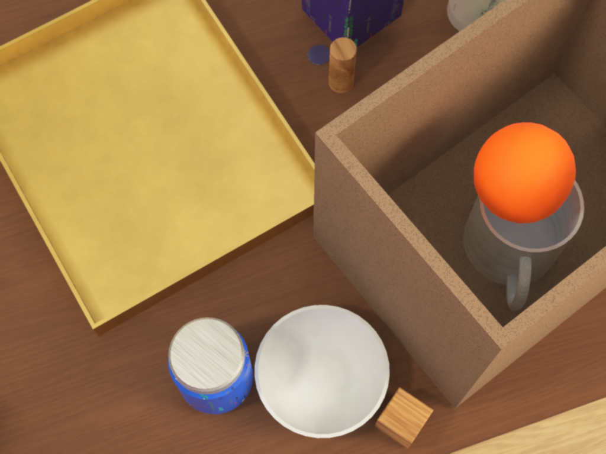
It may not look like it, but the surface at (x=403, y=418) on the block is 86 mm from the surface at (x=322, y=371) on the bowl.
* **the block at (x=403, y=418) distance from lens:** 826 mm.
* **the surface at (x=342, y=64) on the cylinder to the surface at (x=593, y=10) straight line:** 224 mm.
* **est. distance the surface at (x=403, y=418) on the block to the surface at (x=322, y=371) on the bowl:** 86 mm.
